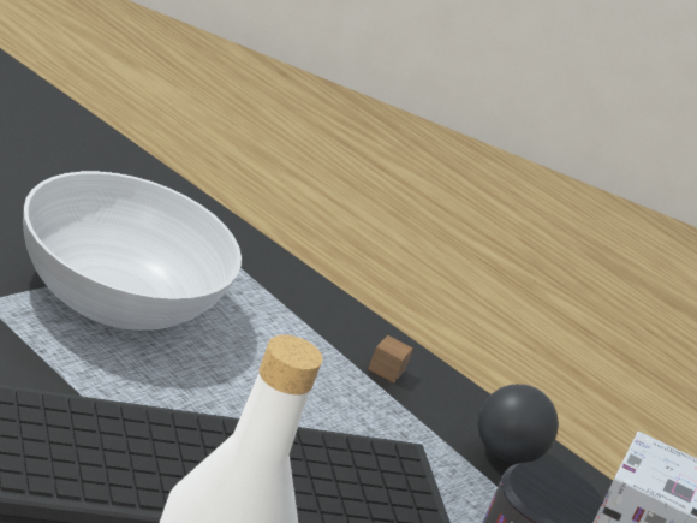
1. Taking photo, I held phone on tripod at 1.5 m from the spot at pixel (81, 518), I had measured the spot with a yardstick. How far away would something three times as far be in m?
4.5 m
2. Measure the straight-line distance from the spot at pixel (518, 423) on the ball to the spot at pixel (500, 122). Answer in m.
about 2.5 m
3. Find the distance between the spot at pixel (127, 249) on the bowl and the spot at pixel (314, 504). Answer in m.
about 0.3 m
